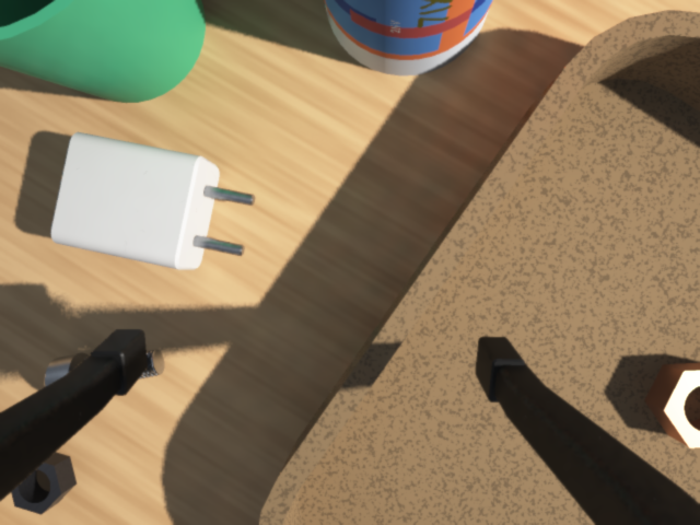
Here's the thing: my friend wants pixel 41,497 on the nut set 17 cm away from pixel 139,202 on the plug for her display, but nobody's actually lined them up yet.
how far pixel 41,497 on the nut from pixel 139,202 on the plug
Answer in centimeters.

~12.3 centimeters

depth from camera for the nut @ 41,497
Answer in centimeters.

~20 centimeters

